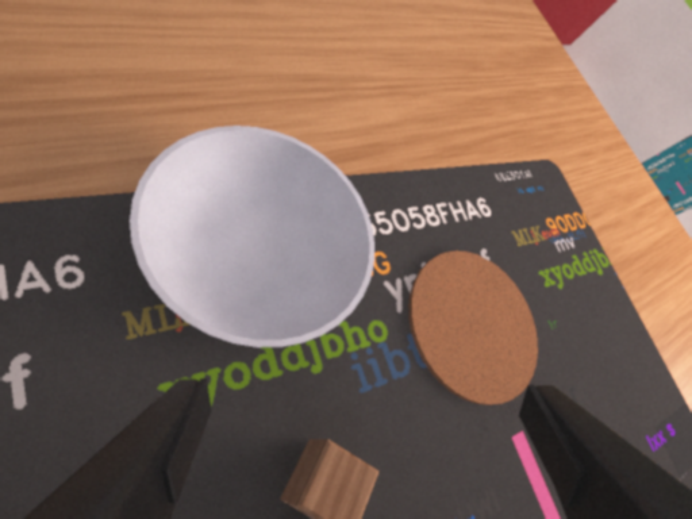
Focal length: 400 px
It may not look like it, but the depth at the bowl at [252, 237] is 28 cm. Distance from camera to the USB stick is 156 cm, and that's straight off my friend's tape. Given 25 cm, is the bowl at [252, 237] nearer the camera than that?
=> No
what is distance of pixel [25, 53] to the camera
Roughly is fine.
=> 27 cm
